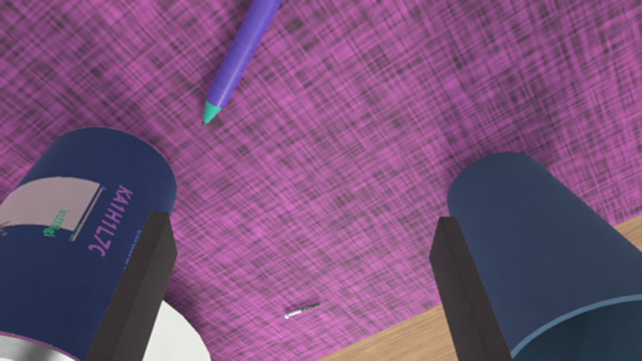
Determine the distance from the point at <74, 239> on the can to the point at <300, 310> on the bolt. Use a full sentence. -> The direct distance between the point at <74, 239> on the can and the point at <300, 310> on the bolt works out to 17.9 cm.
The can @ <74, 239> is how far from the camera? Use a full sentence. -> Along the camera's viewing axis, the can @ <74, 239> is 15.6 cm out.
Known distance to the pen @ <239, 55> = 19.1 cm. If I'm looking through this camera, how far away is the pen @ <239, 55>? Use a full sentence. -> The depth of the pen @ <239, 55> is 19.1 cm.
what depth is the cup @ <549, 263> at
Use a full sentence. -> The distance from the camera to the cup @ <549, 263> is 17 cm.
